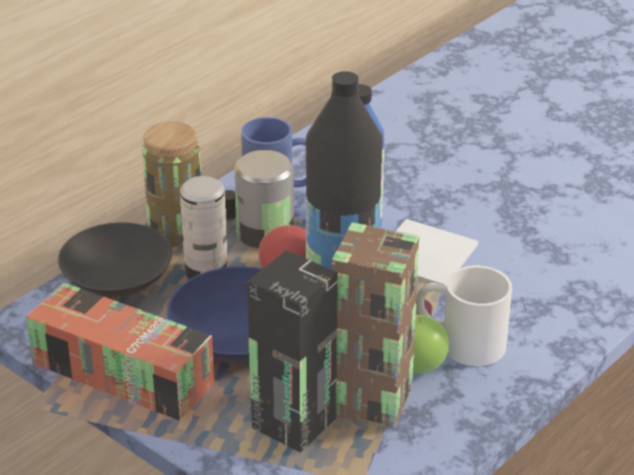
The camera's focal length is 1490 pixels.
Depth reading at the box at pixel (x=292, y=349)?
I'd say 1.53 m.
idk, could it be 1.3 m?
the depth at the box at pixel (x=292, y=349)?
It's roughly 1.53 m from the lens.
